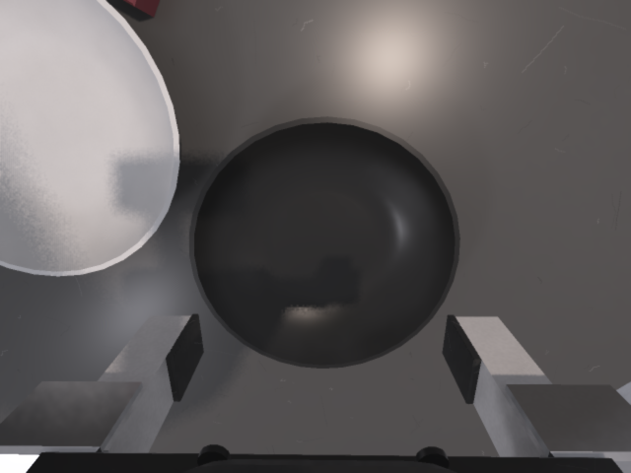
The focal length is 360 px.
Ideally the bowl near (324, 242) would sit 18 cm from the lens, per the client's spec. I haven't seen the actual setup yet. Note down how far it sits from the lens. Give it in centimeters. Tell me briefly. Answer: It's roughly 25 cm from the lens.
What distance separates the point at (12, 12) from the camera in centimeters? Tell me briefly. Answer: Around 19 cm.
